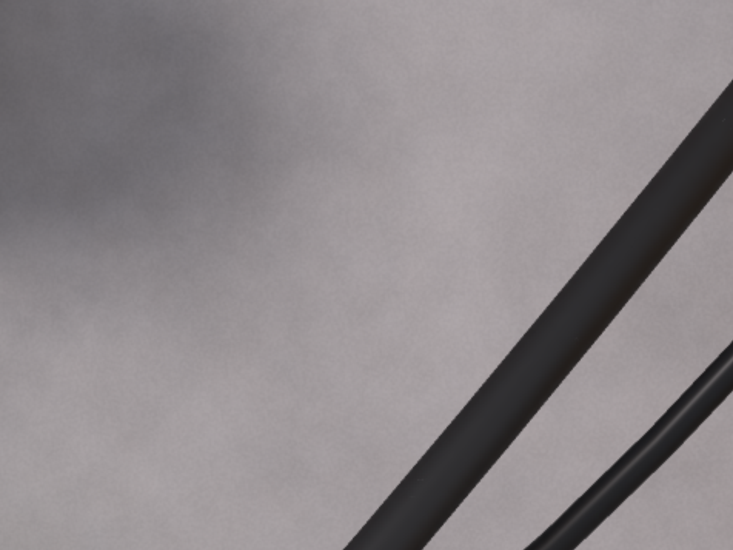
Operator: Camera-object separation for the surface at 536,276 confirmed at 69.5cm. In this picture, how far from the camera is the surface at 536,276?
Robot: From what you told me, 69.5cm.
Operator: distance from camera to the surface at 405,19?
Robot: The camera is 69.3cm from the surface at 405,19.
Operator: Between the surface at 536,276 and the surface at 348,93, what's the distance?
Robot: Straight line: 5.5cm.
